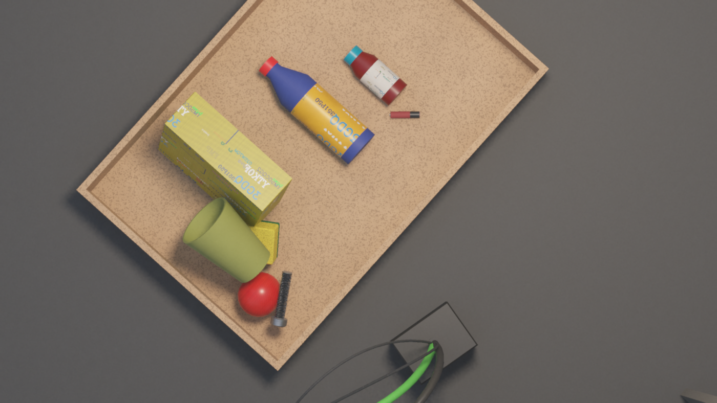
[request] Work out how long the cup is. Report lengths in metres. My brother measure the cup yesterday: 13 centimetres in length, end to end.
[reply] 0.13
